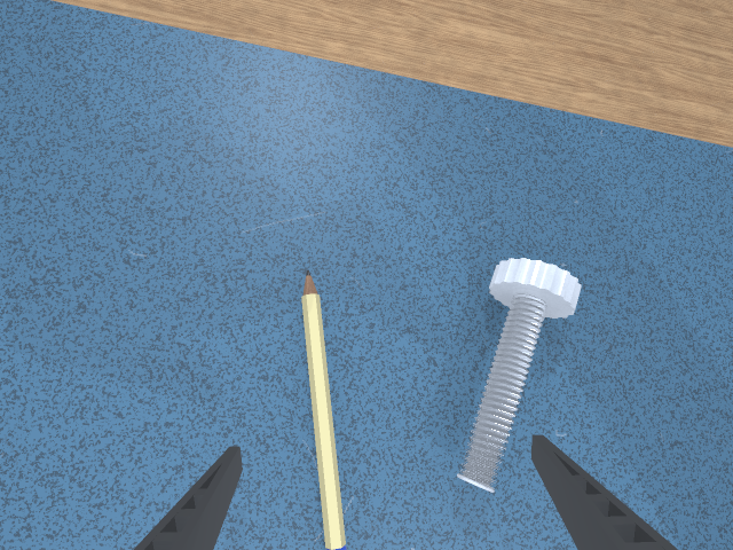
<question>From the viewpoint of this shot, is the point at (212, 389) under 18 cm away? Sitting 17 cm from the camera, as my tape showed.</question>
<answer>yes</answer>
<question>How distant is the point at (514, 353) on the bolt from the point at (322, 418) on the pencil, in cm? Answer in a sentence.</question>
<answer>I get 7.7 cm.</answer>
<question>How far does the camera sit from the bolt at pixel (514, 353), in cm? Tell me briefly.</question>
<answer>Depth: 17 cm.</answer>
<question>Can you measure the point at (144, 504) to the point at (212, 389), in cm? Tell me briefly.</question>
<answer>4.4 cm</answer>
